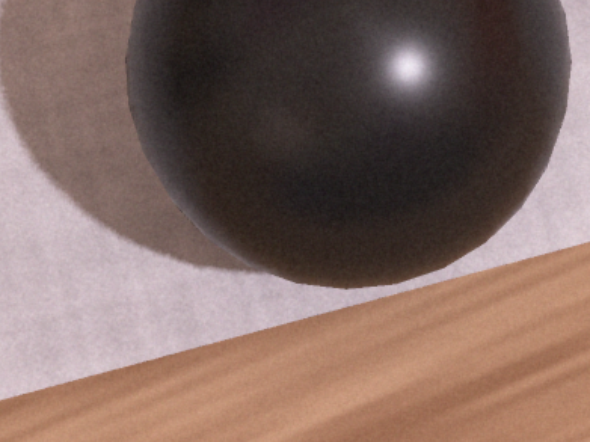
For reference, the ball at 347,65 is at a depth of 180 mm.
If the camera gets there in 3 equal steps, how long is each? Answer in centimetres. 6
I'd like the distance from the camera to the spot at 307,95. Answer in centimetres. 18.1
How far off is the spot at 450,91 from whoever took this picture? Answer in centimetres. 18.2
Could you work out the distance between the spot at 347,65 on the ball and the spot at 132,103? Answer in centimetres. 3.1
